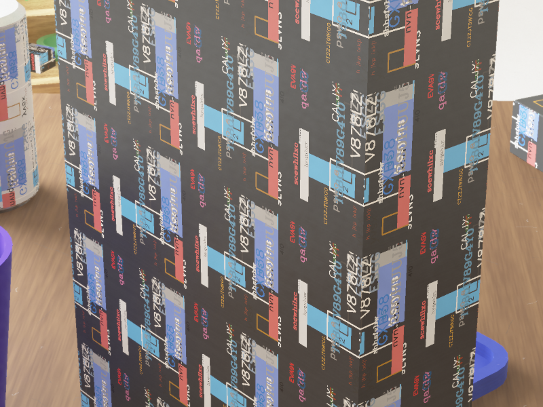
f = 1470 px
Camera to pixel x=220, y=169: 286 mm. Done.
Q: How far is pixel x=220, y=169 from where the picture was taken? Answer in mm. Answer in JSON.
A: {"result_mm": 286}
